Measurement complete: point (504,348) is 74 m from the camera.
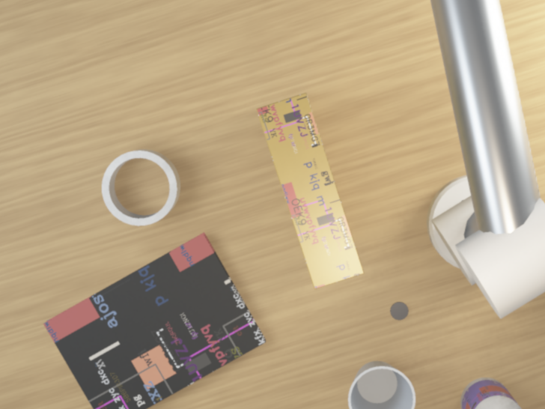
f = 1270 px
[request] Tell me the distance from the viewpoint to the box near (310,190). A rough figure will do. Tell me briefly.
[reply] 1.3 m from the camera.
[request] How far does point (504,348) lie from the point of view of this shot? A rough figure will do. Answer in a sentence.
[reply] It looks closer to 1.6 m, so I'd double-check that 74 m.
